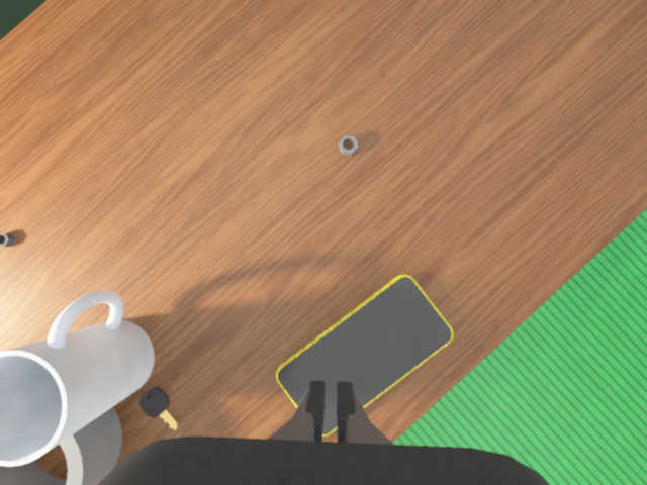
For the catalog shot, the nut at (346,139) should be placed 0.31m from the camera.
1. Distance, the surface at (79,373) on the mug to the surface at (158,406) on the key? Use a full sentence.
The surface at (79,373) on the mug and the surface at (158,406) on the key are 0.104m apart.
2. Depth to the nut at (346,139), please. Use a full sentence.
The camera sees the nut at (346,139) at a depth of 0.305m.
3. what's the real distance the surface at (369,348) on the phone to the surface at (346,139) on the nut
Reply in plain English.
Straight-line distance, the surface at (369,348) on the phone to the surface at (346,139) on the nut: 0.197m.
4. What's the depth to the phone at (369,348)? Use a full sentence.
The camera is separated from the phone at (369,348) by 0.293m.
